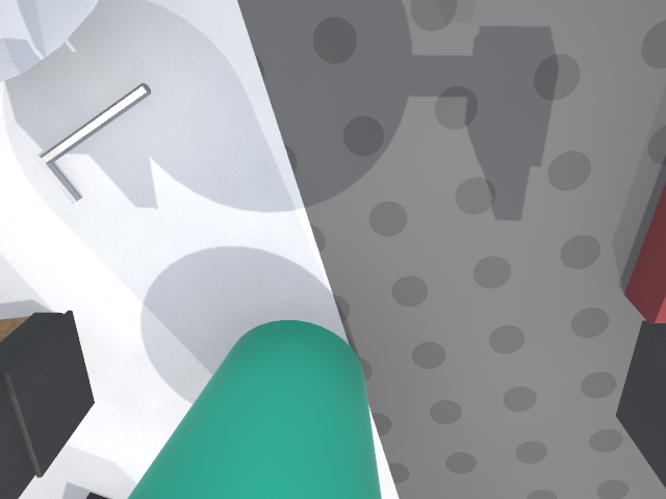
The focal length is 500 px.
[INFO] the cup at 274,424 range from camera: 12 centimeters
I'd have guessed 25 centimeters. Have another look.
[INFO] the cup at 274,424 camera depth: 12 centimeters
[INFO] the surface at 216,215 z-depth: 16 centimeters
